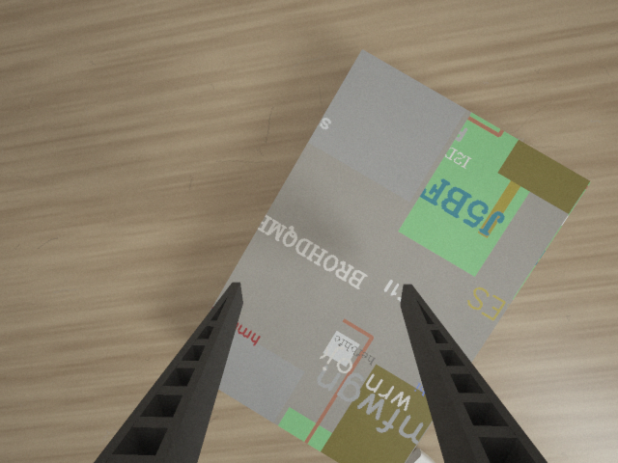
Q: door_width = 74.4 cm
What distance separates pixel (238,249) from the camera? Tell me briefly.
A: I'd estimate 17.7 cm.
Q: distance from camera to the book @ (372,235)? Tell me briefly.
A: Around 15.2 cm.
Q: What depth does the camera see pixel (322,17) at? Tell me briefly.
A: Looks like 16.8 cm.
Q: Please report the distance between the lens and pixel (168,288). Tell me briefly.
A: The depth is 18 cm.
